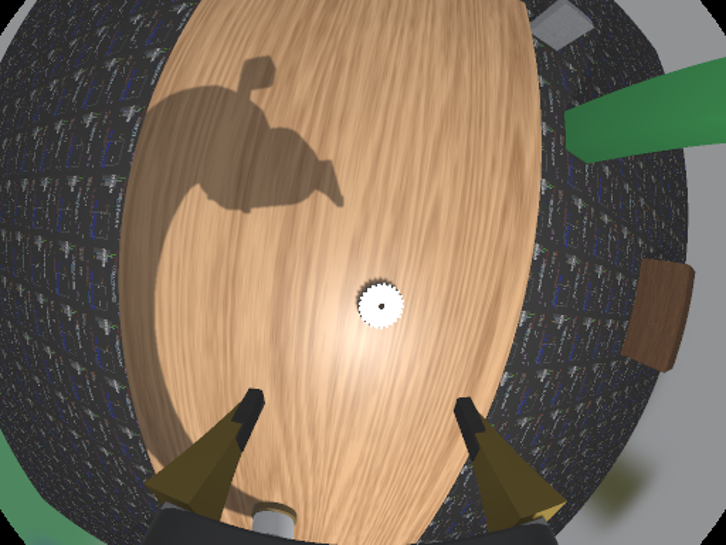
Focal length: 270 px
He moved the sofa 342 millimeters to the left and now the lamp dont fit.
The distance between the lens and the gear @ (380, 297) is 317 millimeters.
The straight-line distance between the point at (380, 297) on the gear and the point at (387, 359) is 91 millimeters.
